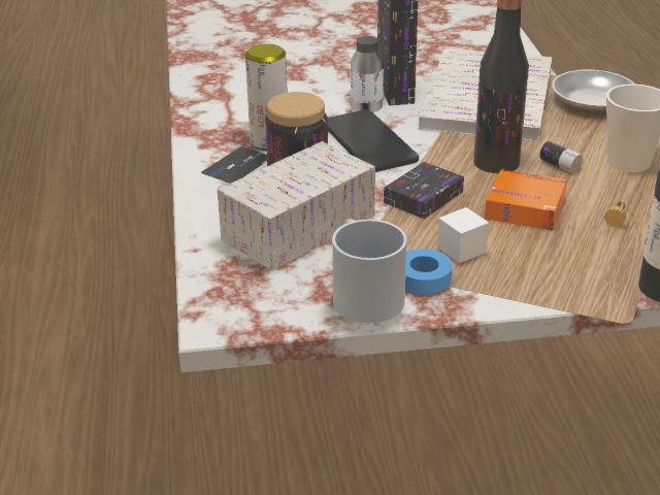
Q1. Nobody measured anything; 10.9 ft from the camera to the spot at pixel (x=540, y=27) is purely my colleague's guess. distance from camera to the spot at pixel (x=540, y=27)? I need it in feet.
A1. About 12.3 ft

